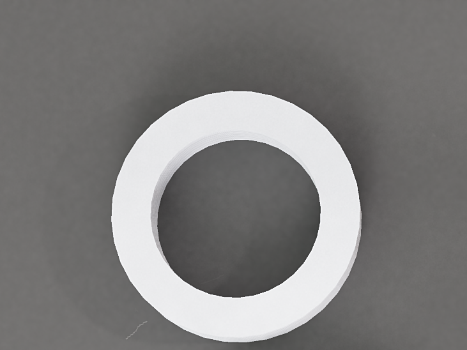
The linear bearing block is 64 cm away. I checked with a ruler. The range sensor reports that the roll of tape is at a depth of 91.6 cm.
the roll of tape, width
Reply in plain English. 11.3 cm
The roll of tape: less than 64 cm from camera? No.
